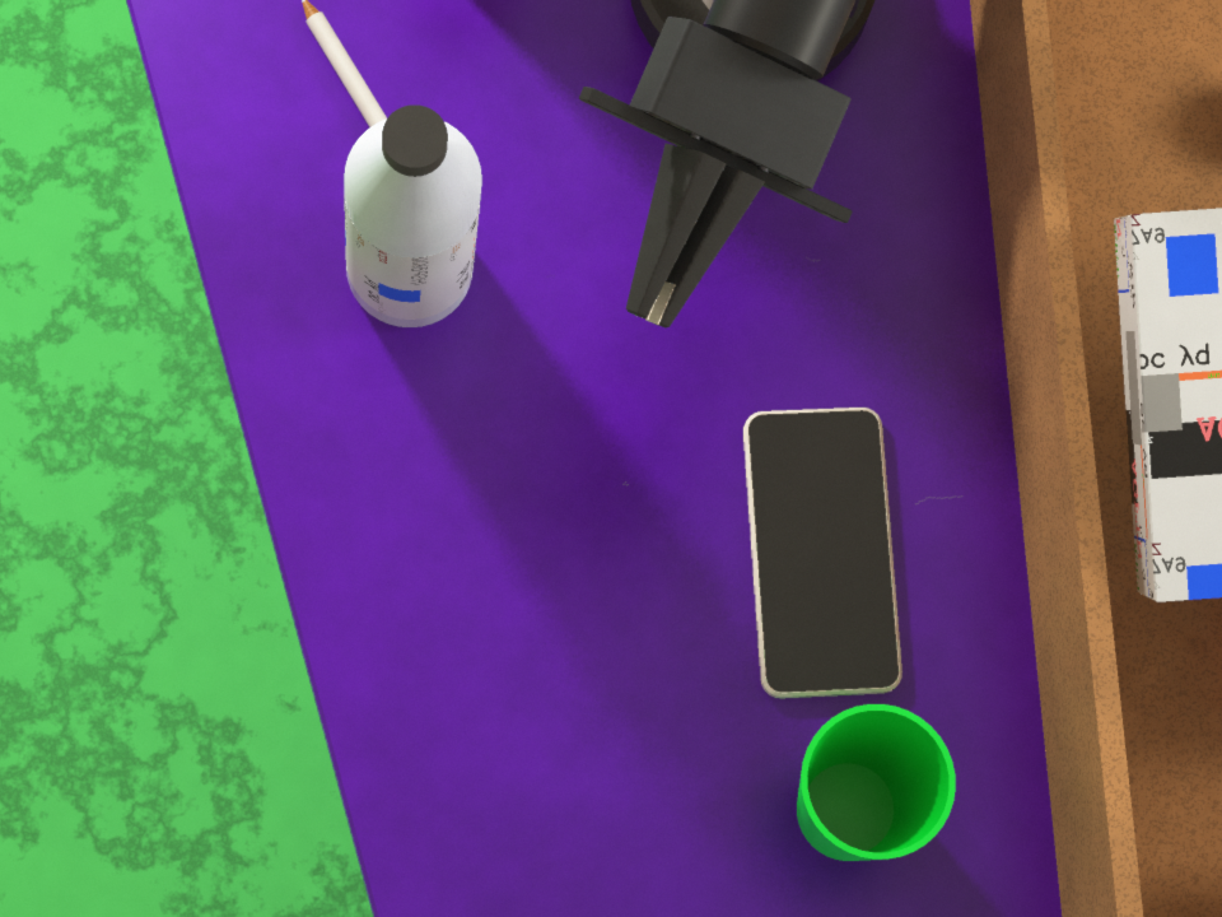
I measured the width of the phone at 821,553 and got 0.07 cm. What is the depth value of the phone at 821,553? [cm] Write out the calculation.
0.07 cm can't be right, so I'll go by the picture.
Real size ≈ 7.1 cm
Edges: (753, 557), (891, 547)
Size in pixels = √((891 - 753)² + (557 - 547)²) = 138 px
Focal length ≈ 3300 px
Distance from the camera = focal length · real size / size in pixels = 3300 · 7.1 / 138 = 169.8 cm
